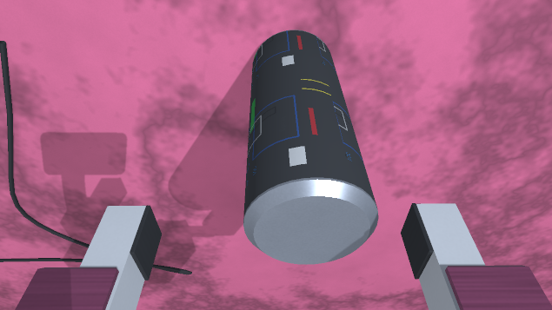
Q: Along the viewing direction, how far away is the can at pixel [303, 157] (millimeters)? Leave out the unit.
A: 128
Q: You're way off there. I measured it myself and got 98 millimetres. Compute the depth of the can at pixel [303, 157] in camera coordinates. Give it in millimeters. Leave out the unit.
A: 98
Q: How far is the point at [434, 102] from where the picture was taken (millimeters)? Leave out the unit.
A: 196
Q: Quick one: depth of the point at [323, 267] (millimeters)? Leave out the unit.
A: 316
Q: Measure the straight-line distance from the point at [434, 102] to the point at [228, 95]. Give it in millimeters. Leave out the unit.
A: 116
